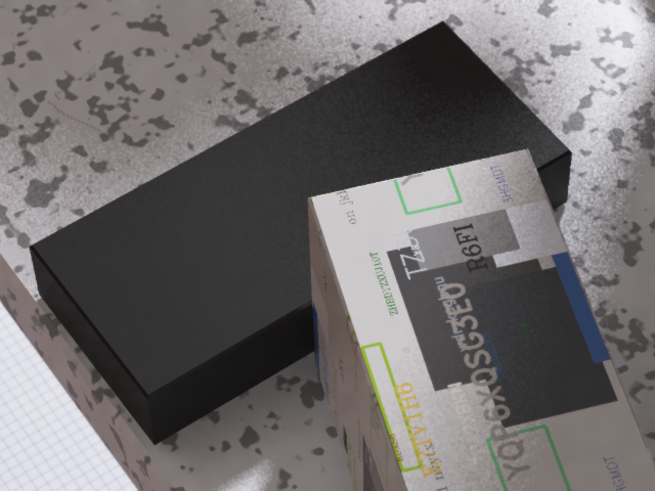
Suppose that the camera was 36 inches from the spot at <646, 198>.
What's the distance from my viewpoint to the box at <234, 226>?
34.2 inches

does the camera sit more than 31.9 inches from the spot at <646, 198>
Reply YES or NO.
YES

